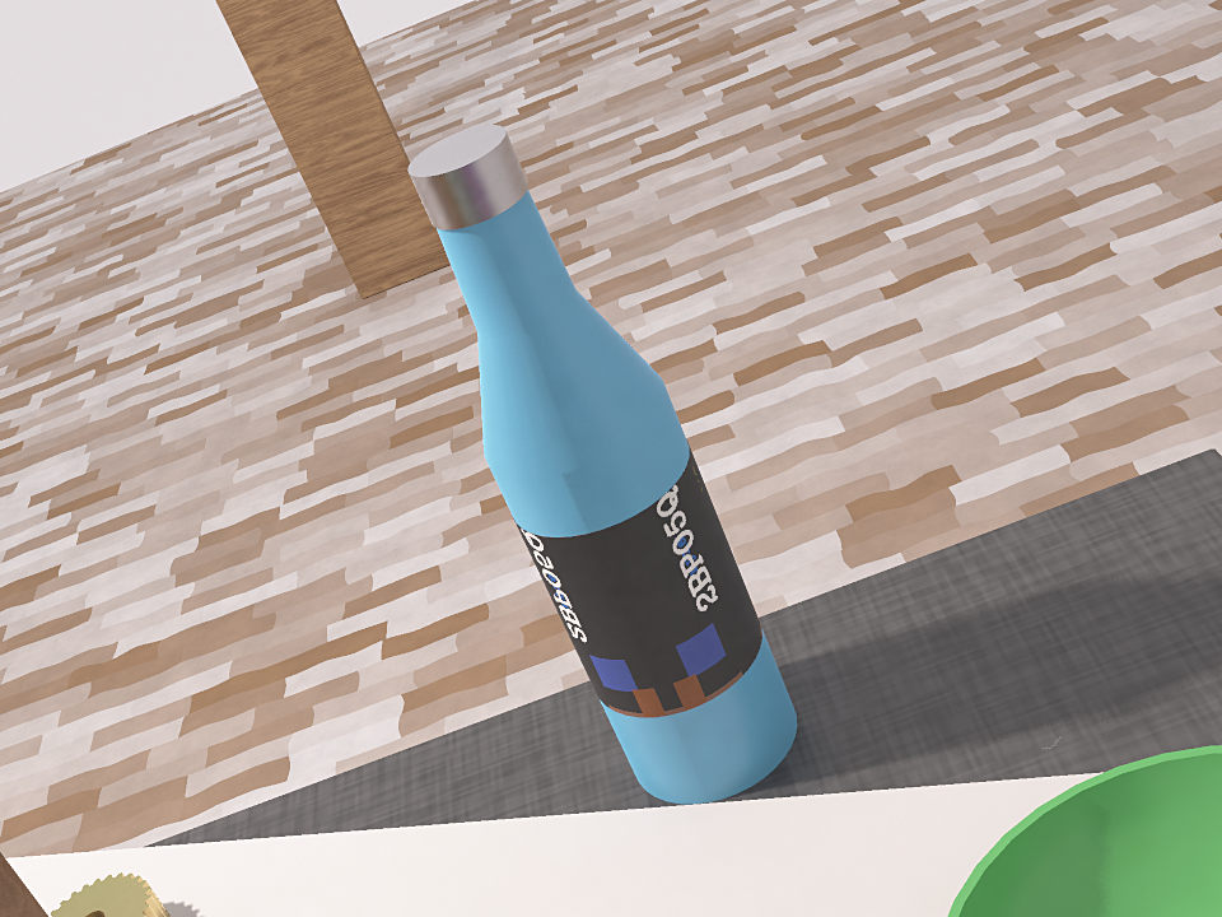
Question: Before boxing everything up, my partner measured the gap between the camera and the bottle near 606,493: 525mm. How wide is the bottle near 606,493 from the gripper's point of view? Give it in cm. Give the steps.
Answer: Distance from the camera = 52.5 cm, as given
Edge pixels: (508, 504), (680, 424)
Size in pixels = √((680 − 508)² + (504 − 424)²) = 190 px
Focal length ≈ 1720 px
True size = distance from the camera × size in pixels ÷ focal length = 52.5 × 190 ÷ 1720 = 5.8 cm
